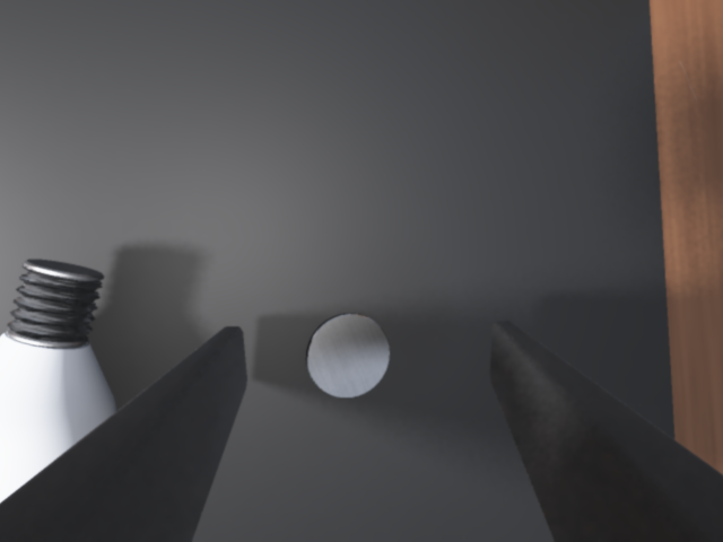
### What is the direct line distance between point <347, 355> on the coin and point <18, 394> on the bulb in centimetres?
About 6.9 cm.

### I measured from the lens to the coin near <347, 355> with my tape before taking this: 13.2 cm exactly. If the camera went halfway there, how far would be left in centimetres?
Going by the figure you gave, it's 6.6 cm.

